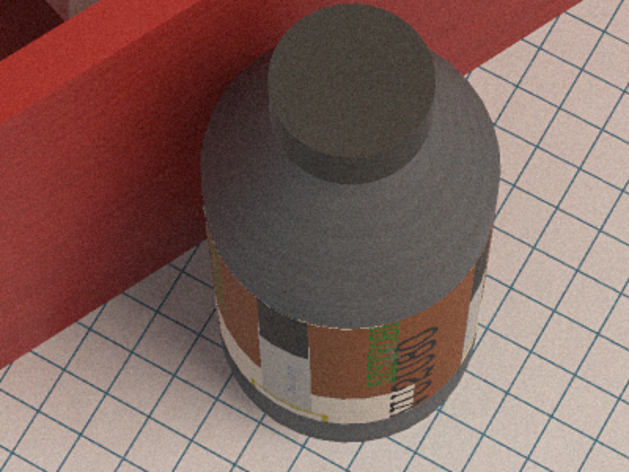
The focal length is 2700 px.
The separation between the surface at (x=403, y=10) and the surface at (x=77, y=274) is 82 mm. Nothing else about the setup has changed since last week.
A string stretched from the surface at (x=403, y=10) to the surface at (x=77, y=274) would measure 82 mm.
